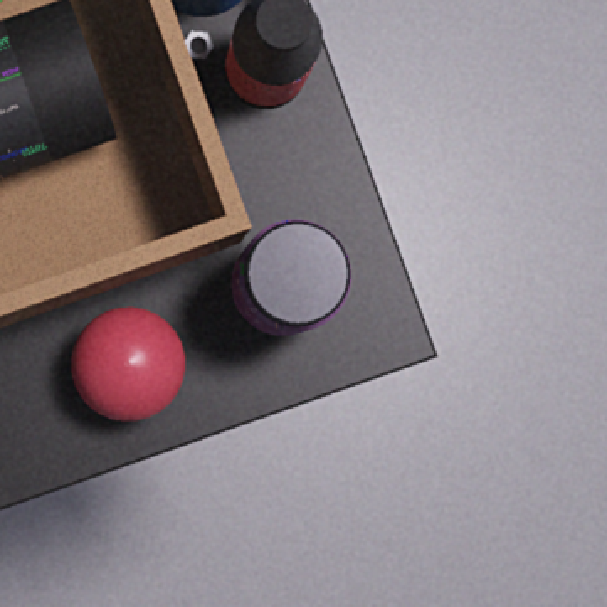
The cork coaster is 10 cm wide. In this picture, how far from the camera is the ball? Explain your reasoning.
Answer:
Actual size ~ 6.5 cm
Edges: (71, 364), (184, 364)
Apparent size = 184 - 71 = 113 px
Focal length ~ 1880 px
Distance from the camera = focal length * actual size / apparent size = 1880 * 6.5 / 113 = 108.1 cm
